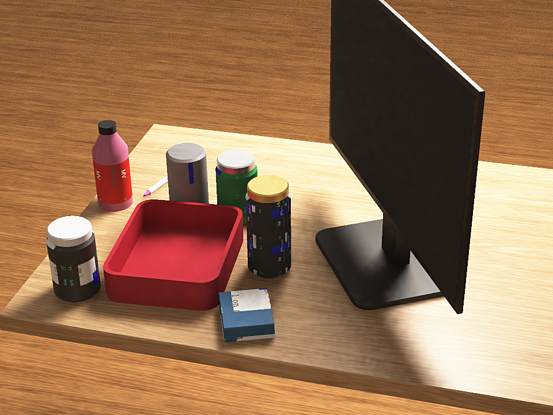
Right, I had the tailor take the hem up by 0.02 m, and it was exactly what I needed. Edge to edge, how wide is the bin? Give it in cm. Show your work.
Depth ≈ 157.9 cm
Opposite edges: (112, 247), (235, 260)
Size in the image = √((235 - 112)² + (260 - 247)²) = 124 px
Focal length ≈ 1020 px
Physical size = depth × size in the image / focal length = 157.9 × 124 / 1020 = 19.2 cm
